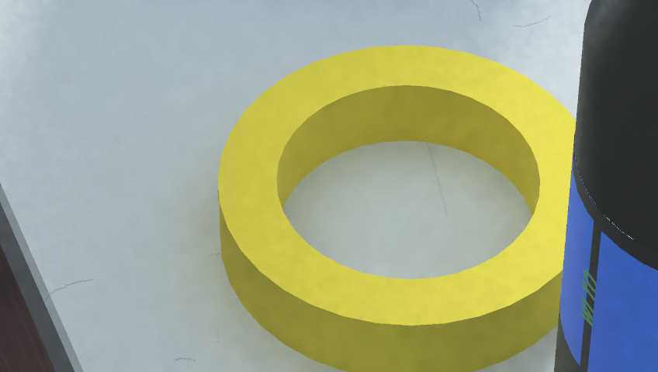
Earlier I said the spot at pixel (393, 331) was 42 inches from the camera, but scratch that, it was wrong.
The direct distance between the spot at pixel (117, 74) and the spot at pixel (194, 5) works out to 1.5 inches.
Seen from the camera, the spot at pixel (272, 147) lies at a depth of 34.7 inches.
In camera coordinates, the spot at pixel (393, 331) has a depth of 33 inches.
